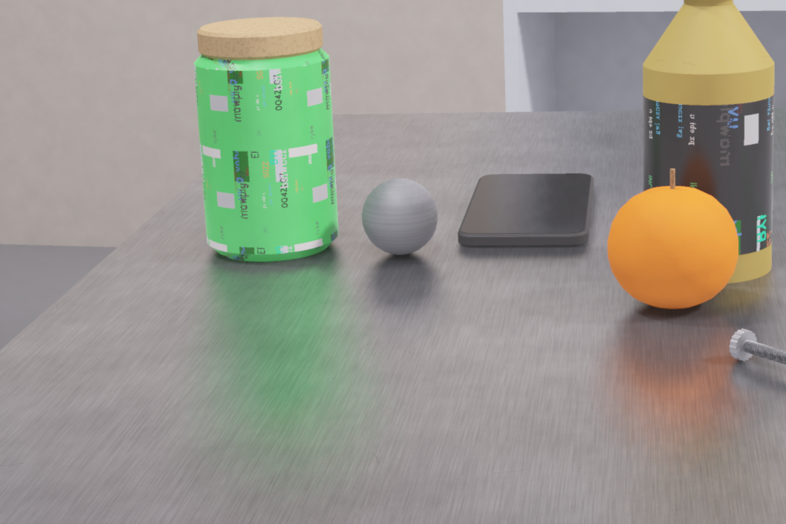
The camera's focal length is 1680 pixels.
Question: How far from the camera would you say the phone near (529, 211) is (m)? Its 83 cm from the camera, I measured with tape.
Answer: 0.83

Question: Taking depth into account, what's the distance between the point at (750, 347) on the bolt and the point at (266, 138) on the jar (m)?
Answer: 0.255

